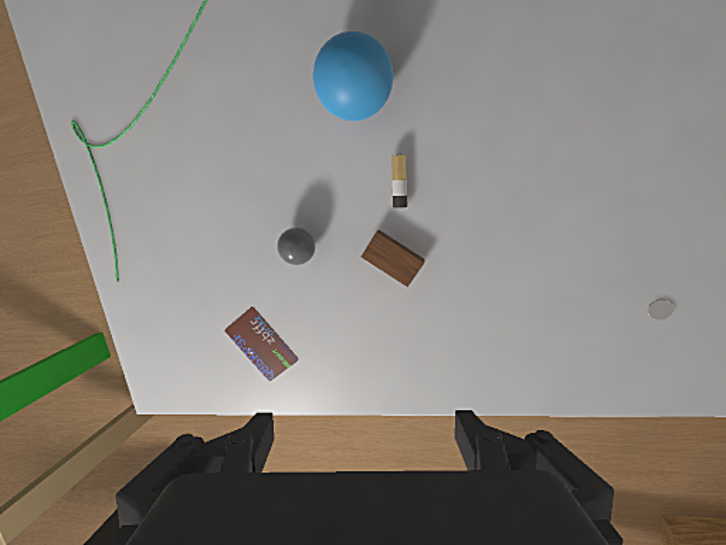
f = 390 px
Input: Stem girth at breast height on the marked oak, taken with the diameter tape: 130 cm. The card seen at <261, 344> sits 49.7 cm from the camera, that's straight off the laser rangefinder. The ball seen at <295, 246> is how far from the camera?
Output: roughly 40.8 cm
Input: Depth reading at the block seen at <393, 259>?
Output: roughly 41.6 cm
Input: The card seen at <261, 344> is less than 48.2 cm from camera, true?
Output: no
